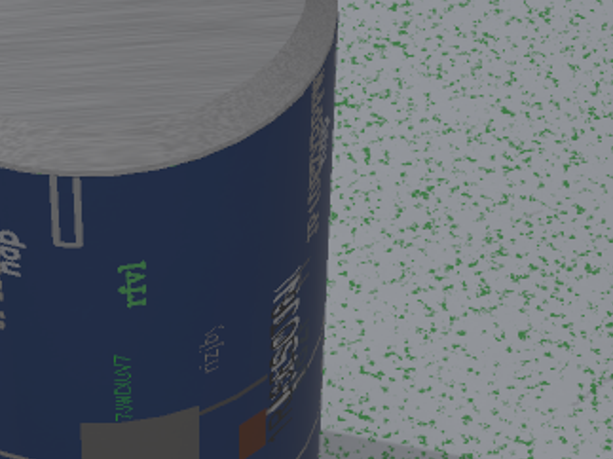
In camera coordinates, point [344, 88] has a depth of 54.1 centimetres.
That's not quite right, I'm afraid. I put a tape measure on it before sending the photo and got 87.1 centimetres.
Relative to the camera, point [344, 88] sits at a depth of 87.1 centimetres.
